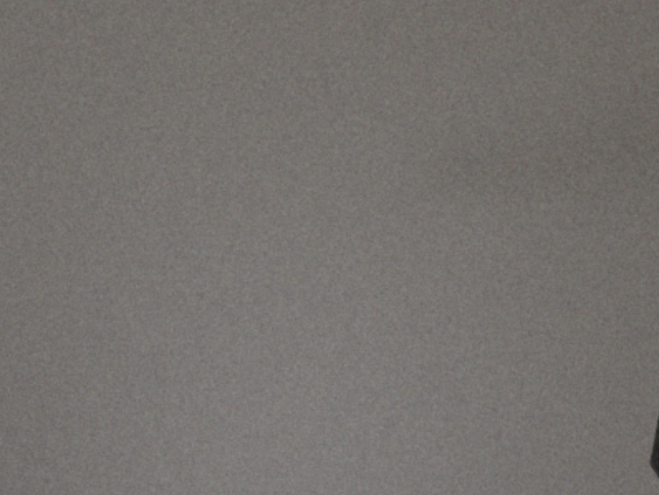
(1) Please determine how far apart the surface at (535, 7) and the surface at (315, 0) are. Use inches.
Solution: 1.4
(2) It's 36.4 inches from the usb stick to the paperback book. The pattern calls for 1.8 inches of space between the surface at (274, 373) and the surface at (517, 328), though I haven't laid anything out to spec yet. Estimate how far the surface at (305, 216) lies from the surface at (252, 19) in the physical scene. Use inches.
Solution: 1.4
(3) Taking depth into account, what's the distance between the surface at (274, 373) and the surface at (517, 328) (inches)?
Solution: 1.9
